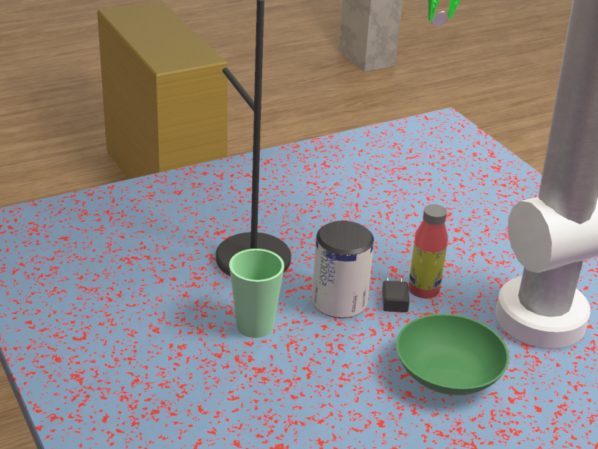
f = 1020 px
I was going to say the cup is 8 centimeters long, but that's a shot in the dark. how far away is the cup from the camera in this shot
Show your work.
Physical span ≈ 11.2 cm
Edges: (256, 249), (256, 337)
Apparent span = 337 - 249 = 88 px
Depth = focal length × physical span / apparent span = 1020 × 11.2 / 88 = 129.8 cm
